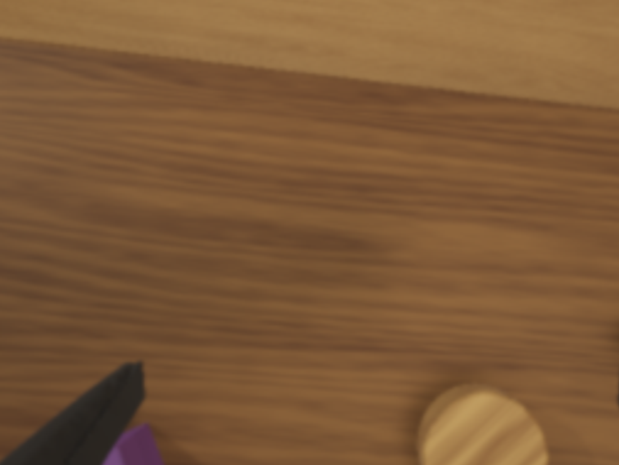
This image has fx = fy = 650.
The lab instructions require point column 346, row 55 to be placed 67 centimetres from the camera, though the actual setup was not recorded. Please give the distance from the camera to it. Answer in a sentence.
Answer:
The depth at point column 346, row 55 is 91.7 centimetres.
